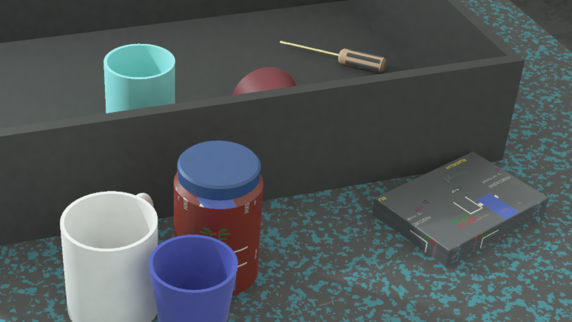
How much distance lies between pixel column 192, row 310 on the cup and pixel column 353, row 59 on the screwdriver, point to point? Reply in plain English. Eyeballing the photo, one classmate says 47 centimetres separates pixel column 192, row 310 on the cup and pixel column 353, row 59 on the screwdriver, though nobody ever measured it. Taking depth into account, pixel column 192, row 310 on the cup and pixel column 353, row 59 on the screwdriver are 53 centimetres apart.
